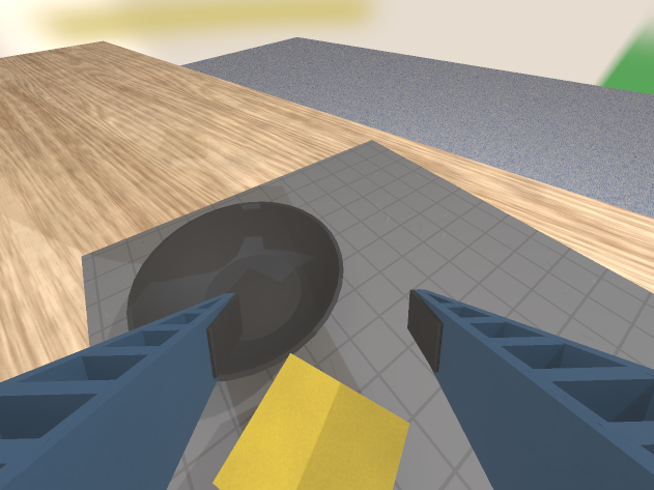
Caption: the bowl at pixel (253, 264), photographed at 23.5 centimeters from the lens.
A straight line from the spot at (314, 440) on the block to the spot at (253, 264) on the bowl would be 16.3 centimeters long.
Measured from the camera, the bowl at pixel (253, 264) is 23.5 centimeters away.
